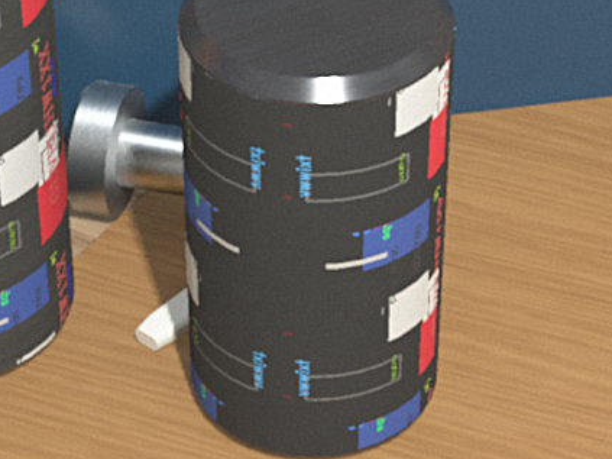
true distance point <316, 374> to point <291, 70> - 8.9 centimetres
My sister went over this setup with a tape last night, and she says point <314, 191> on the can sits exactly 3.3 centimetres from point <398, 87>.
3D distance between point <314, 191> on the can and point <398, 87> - 3.3 centimetres
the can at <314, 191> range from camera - 58.5 centimetres
